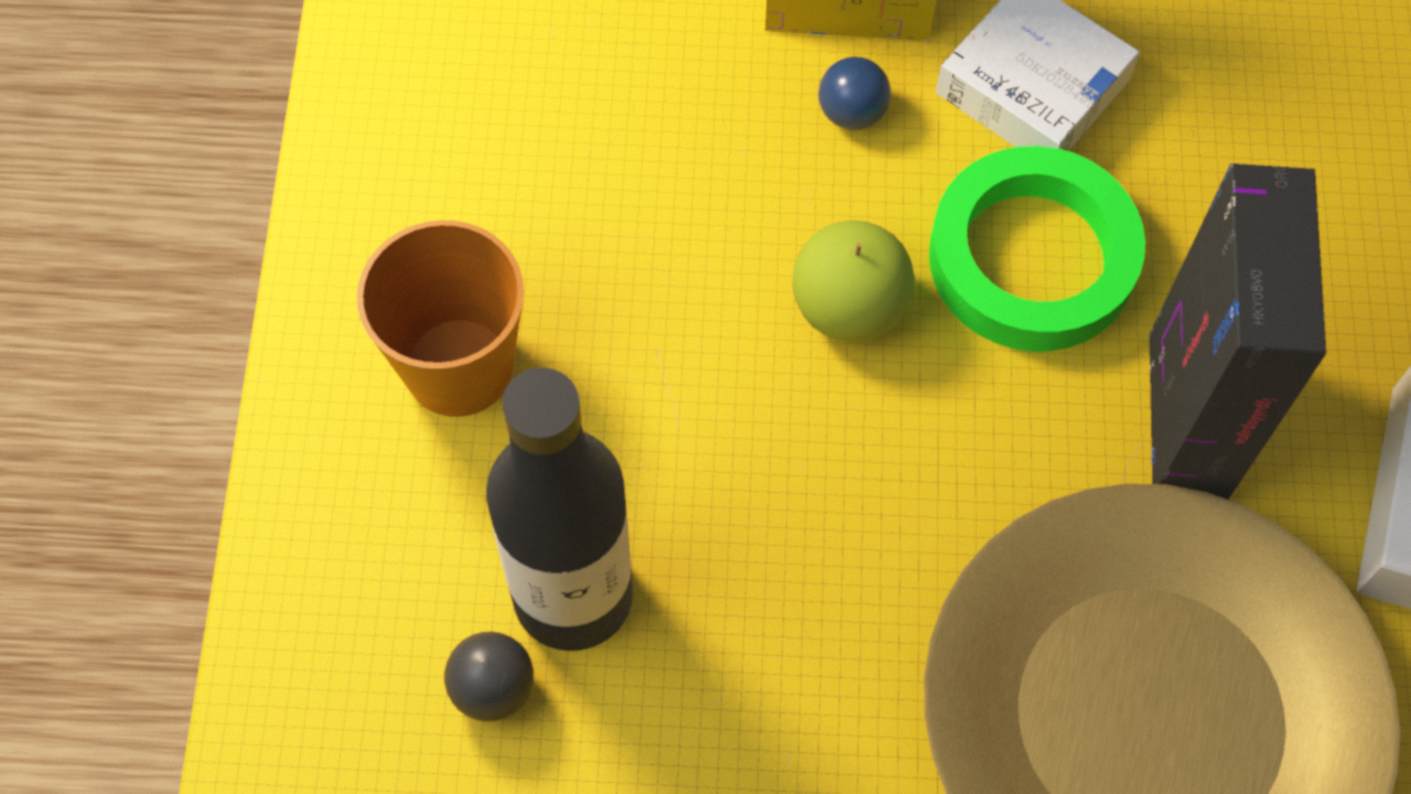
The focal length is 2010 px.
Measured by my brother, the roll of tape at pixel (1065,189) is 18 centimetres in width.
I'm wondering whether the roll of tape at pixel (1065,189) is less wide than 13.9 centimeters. no
